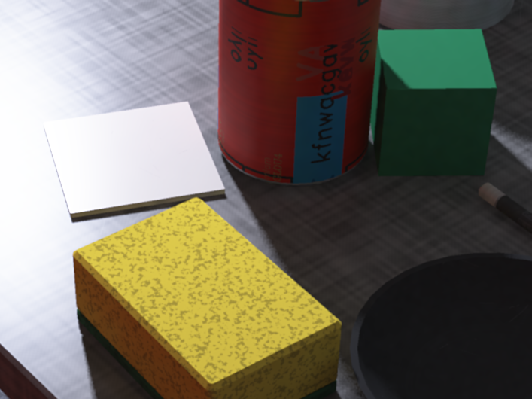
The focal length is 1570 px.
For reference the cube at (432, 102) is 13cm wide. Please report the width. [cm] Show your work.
Actual size: about 13.0 cm (given)
There's nothing to calculate: the width is 13.0 cm.
